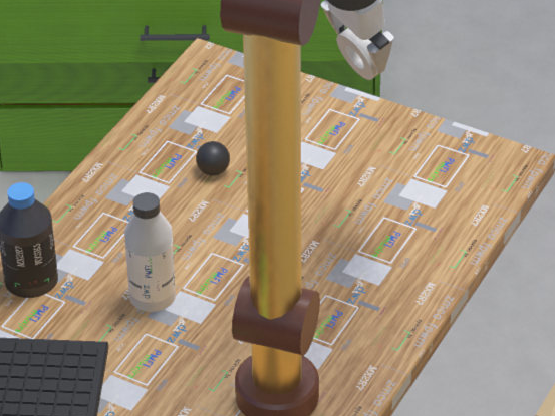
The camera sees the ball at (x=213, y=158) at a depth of 2.52 meters.
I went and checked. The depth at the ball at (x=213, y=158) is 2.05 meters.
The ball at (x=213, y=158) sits 2.05 meters from the camera.
